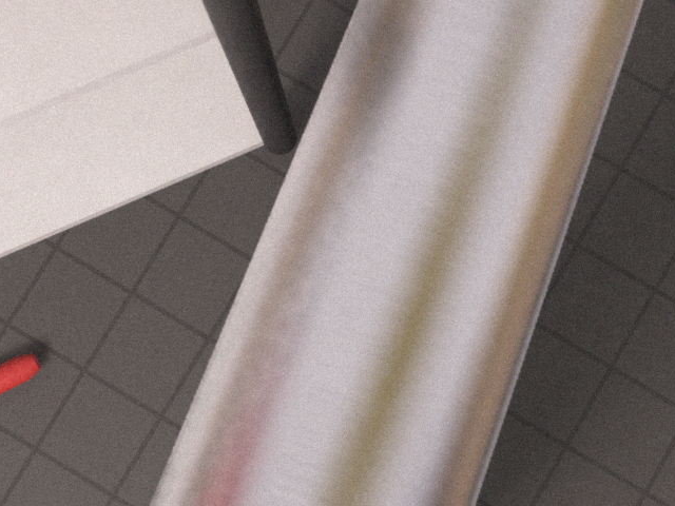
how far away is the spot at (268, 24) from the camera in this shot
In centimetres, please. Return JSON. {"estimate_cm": 65.1}
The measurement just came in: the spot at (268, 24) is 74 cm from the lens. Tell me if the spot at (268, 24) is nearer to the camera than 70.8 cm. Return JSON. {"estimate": false}
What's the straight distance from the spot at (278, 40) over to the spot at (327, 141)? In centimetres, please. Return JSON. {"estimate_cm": 42.4}
